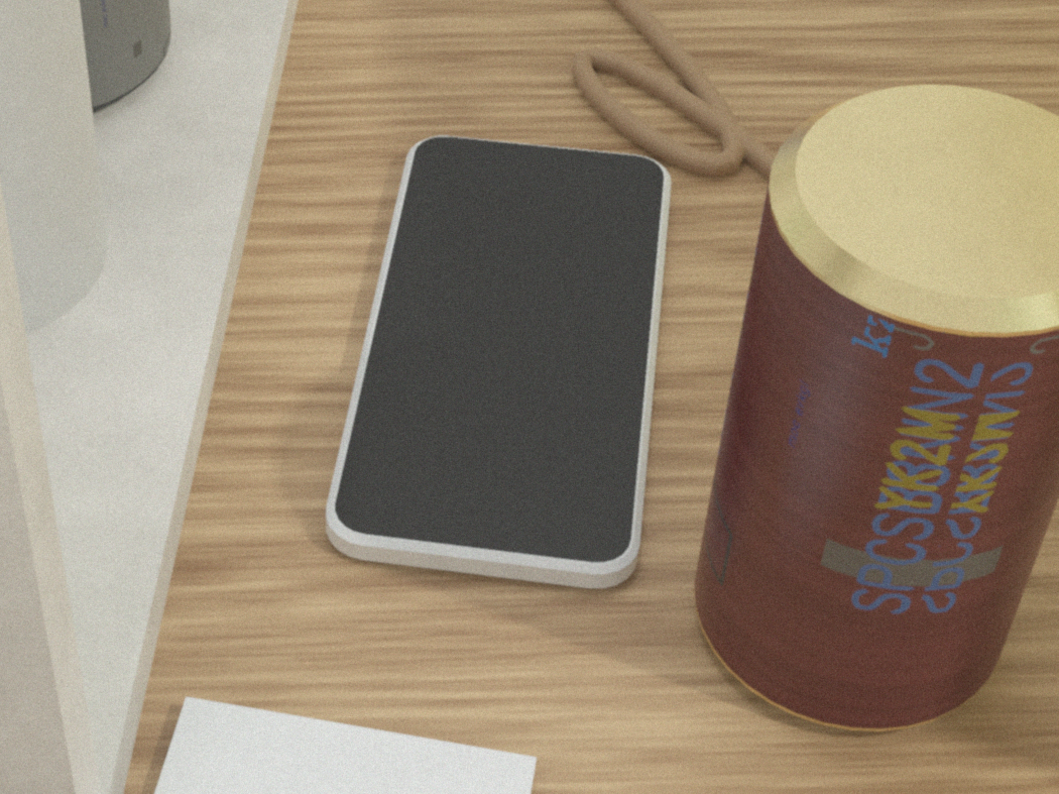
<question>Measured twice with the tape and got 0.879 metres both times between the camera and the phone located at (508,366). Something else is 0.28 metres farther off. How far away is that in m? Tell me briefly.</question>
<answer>Going by the figure you gave, it's 1.159 metres.</answer>
